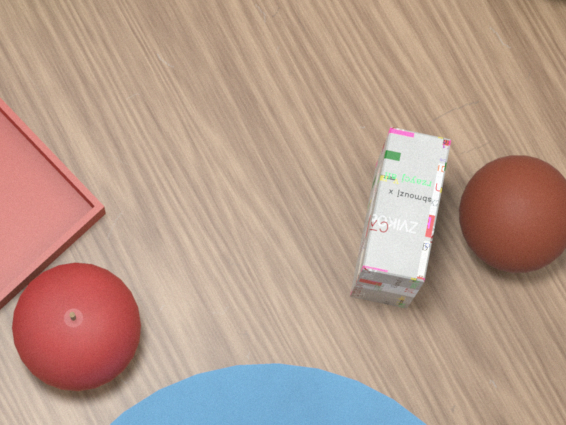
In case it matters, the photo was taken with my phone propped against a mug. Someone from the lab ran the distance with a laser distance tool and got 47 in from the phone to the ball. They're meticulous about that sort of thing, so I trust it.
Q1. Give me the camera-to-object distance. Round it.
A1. 47 in

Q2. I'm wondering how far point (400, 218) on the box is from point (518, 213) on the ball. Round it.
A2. 3 in

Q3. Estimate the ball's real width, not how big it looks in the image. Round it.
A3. 3 in

